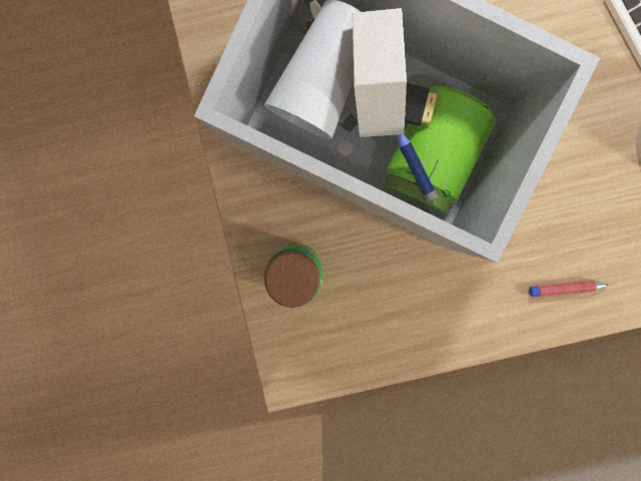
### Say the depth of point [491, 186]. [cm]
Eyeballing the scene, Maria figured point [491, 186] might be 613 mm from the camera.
54 centimetres.

